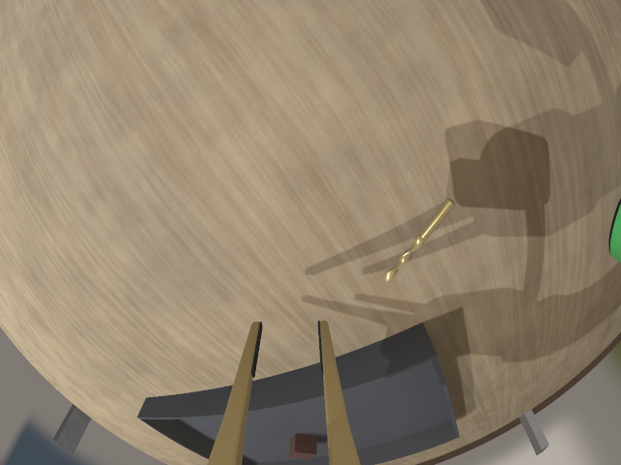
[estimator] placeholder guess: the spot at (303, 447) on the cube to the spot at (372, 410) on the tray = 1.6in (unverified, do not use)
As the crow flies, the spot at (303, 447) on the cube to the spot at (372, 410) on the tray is 3.6in.
